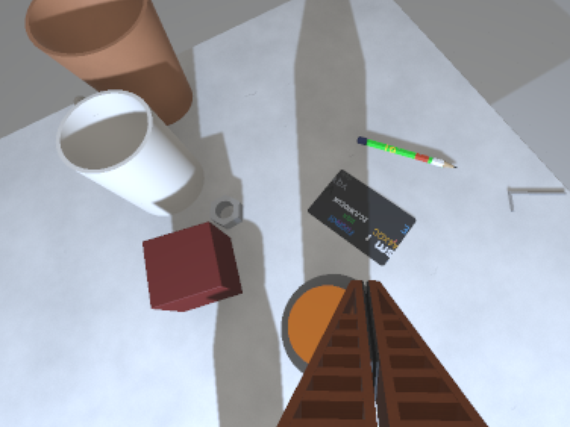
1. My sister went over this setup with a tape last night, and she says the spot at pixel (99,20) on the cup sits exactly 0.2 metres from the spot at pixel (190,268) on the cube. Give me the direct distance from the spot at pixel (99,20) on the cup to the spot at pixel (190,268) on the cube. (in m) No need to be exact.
0.2 metres
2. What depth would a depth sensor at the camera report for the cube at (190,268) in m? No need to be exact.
0.22 metres
